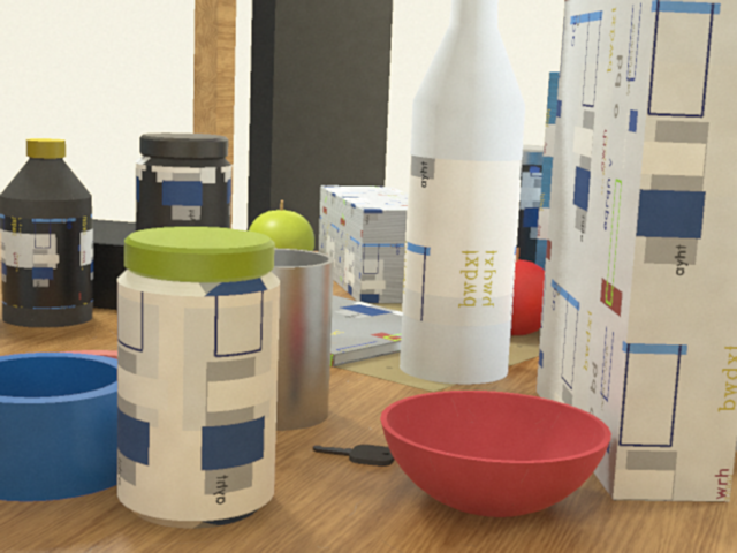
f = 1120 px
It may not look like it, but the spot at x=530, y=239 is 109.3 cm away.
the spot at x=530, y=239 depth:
109.3 cm.
